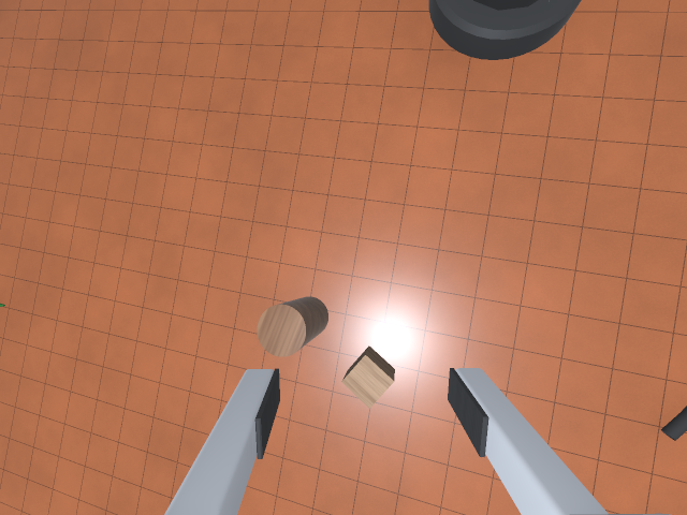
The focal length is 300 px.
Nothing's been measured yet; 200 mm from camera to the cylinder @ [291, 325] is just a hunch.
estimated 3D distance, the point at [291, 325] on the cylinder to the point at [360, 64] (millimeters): 180
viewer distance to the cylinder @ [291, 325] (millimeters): 153
